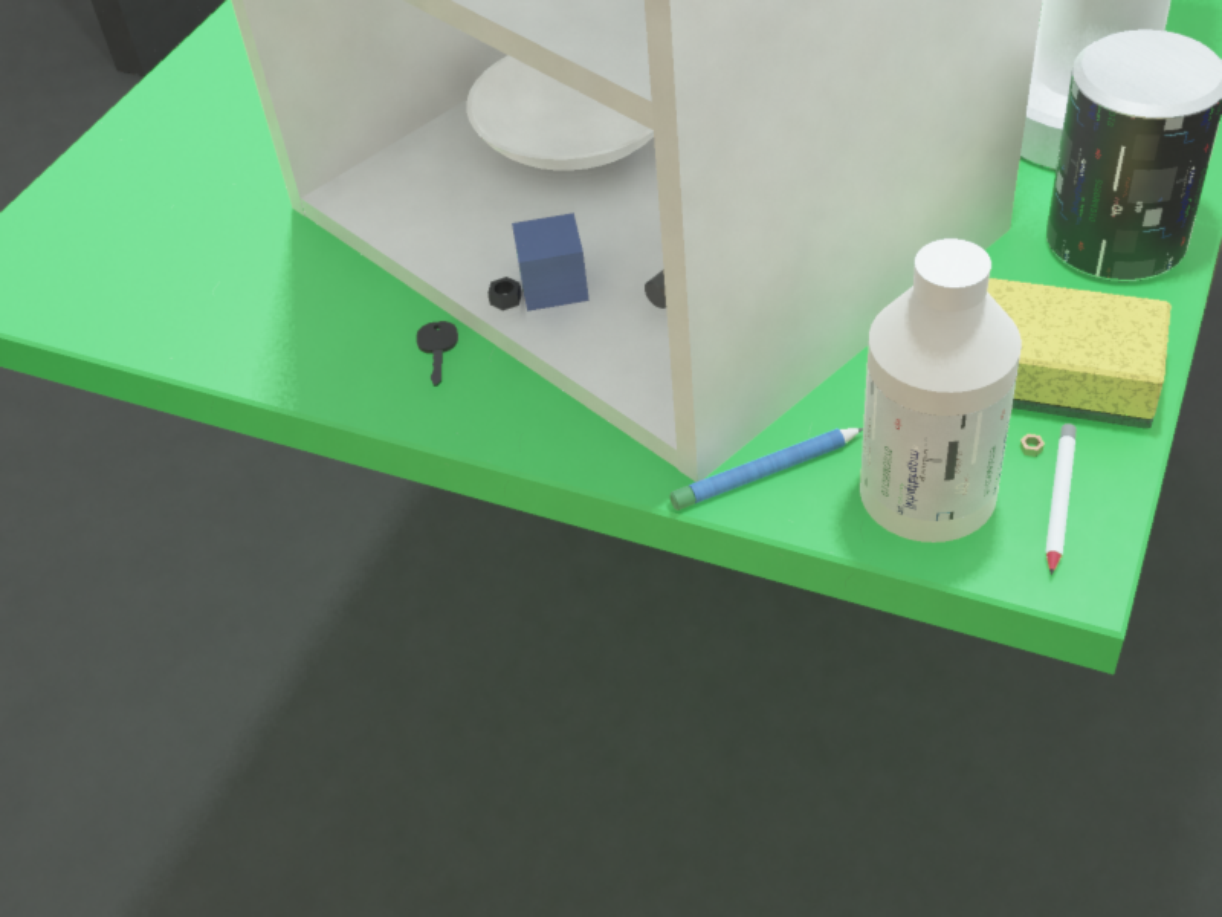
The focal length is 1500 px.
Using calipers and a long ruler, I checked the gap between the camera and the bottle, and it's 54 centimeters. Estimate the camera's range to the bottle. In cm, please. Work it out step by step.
Depth = 54.0 cm (as stated)
Answer: 54.0 cm
